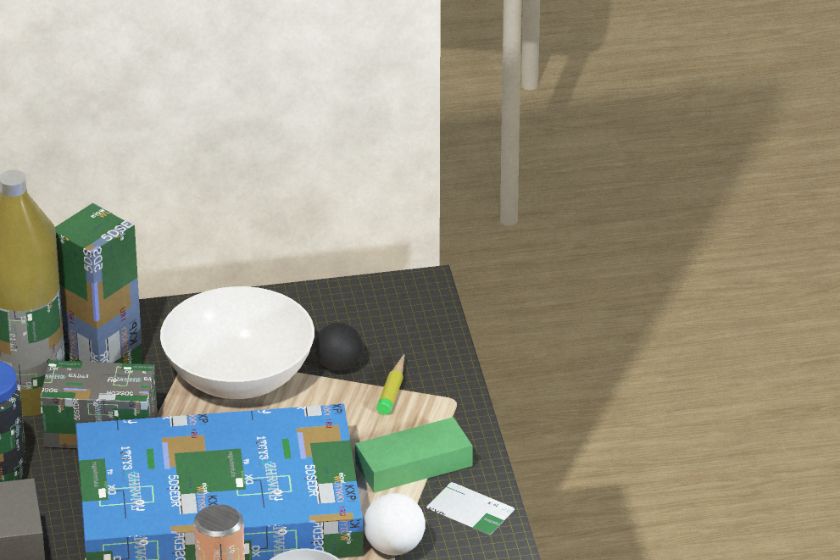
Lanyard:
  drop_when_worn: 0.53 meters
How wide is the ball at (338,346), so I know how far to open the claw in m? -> Measured across, the ball at (338,346) comes to 0.06 meters.
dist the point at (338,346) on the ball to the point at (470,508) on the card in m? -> The straight-line distance between the point at (338,346) on the ball and the point at (470,508) on the card is 0.29 meters.
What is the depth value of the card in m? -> The depth of the card is 4.45 meters.
